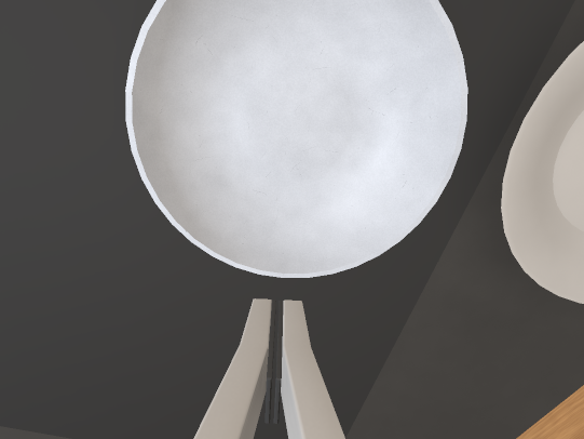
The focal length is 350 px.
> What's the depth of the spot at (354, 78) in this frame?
about 19.5 centimeters
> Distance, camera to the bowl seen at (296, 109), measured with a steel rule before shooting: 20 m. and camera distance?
About 20.1 centimeters, going by the photo. Is 20 m a typo?
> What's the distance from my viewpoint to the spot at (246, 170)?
about 21.5 centimeters
